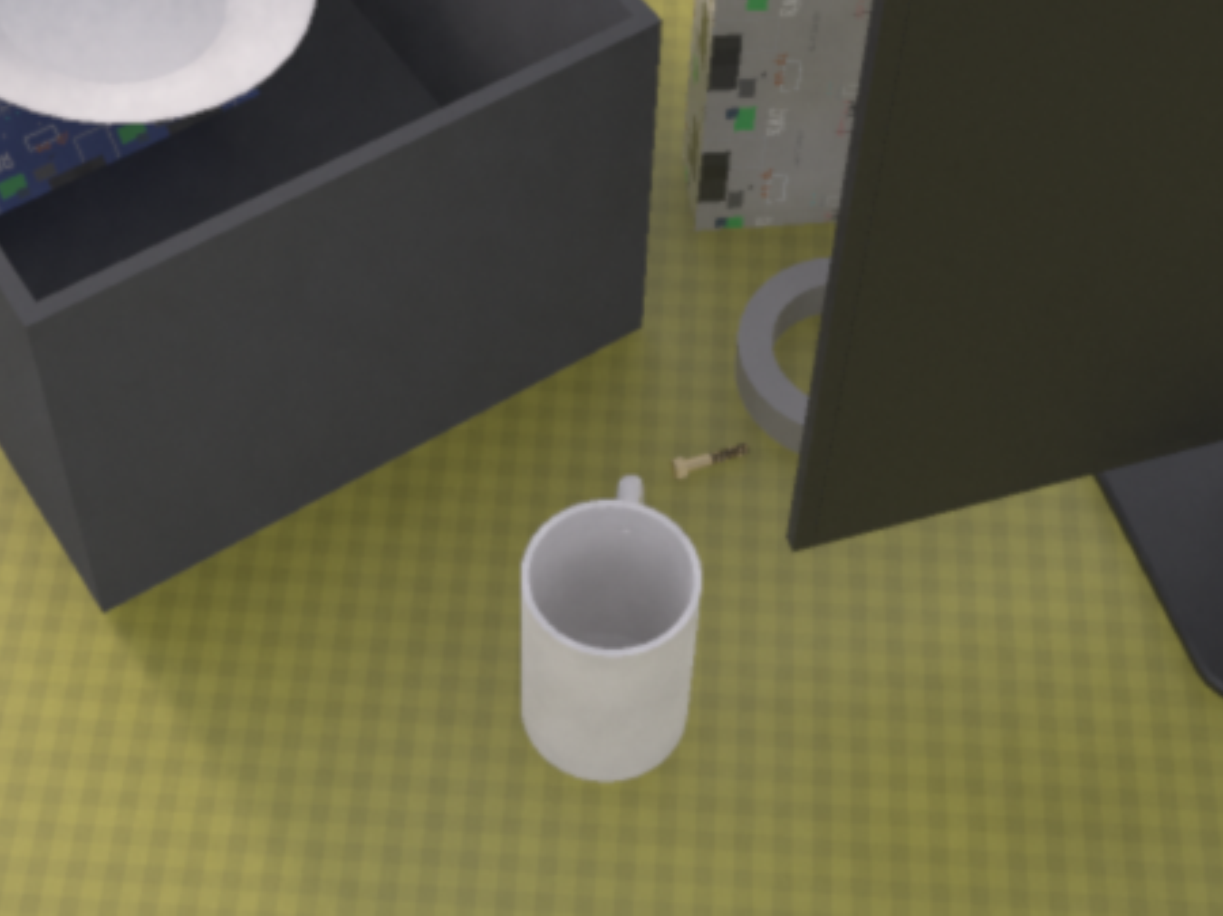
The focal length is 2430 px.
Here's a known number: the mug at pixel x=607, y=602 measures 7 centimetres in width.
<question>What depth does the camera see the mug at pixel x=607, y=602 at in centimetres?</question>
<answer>108.2 centimetres</answer>
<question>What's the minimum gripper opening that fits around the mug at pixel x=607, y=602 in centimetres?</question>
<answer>7 centimetres</answer>
